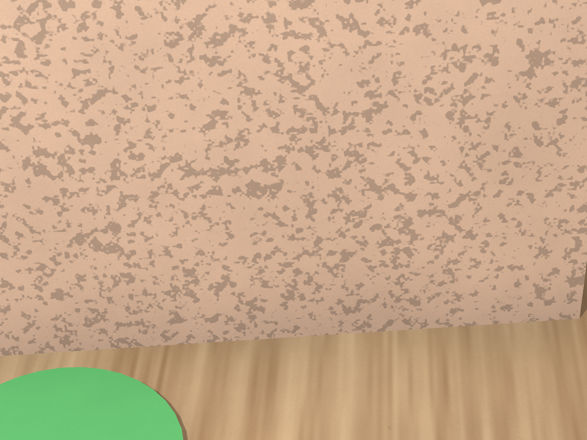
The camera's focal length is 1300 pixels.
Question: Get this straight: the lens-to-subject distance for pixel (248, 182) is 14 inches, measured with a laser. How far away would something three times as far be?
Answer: 42 inches

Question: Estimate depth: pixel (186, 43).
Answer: 12.9 inches

